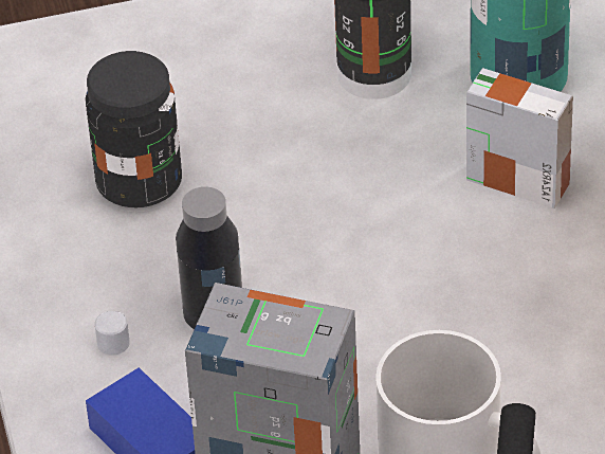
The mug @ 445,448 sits 1.9 metres from the camera.
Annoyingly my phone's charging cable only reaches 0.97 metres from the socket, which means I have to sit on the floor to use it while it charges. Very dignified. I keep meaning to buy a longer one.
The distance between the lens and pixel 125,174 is 2.12 metres.
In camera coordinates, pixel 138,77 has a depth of 2.1 metres.
